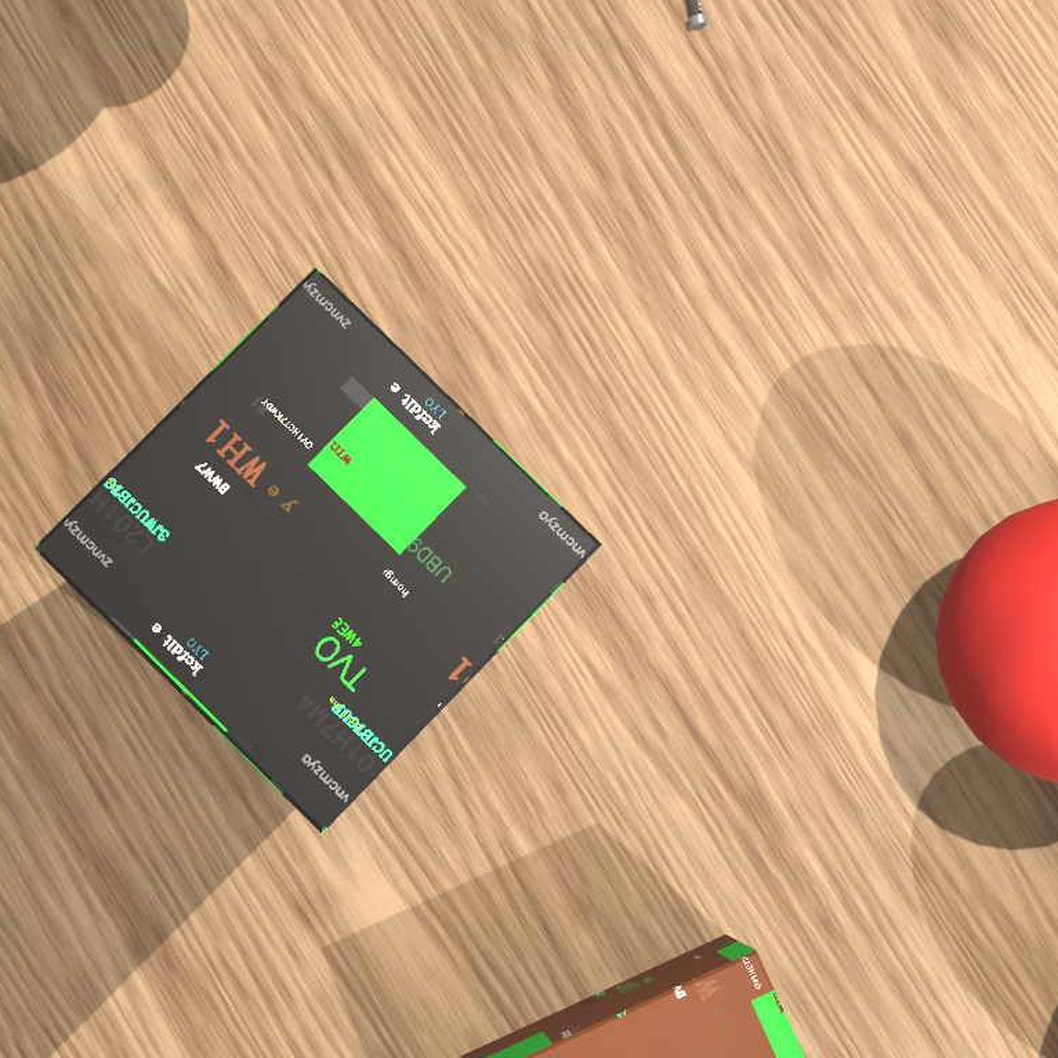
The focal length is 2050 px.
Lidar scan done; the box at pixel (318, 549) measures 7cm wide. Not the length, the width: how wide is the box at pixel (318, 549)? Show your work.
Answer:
Actual size = 7.0 cm (given)
There's nothing to calculate: the width is 7.0 cm.
